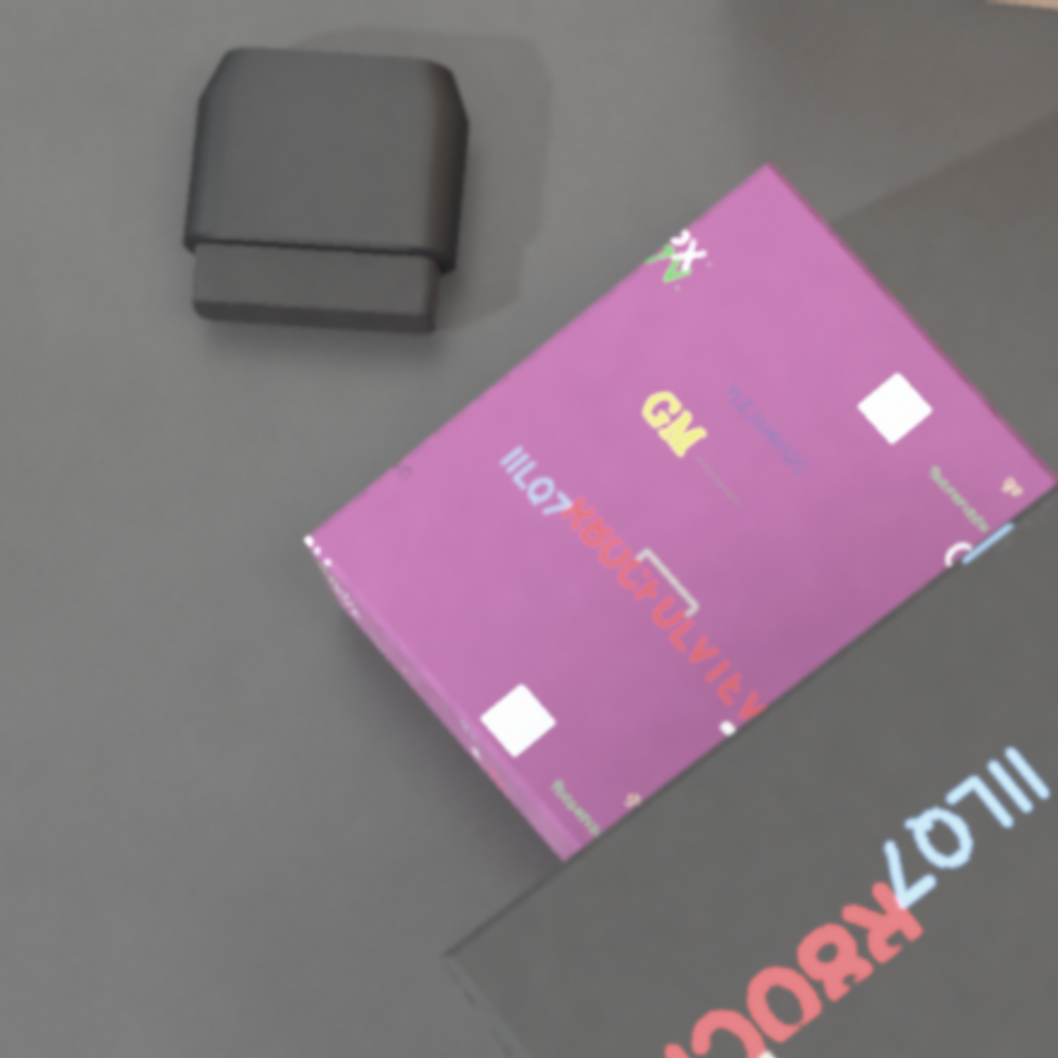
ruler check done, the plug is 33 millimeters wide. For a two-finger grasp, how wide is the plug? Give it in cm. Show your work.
Physical span = 3.3 cm (as stated)
There's nothing to calculate: the width is 3.3 cm.
